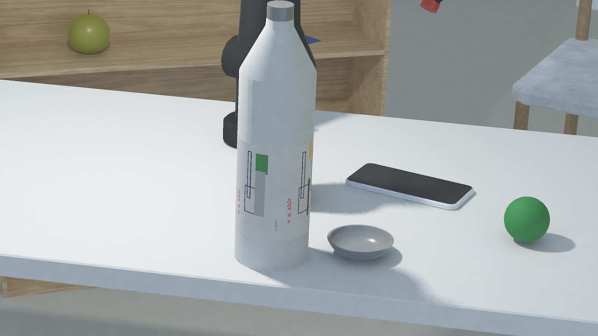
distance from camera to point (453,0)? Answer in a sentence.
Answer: Point (453,0) sits about 16.7 feet away.
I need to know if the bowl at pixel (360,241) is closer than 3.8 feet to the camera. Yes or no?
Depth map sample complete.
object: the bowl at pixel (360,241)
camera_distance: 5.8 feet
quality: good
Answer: No
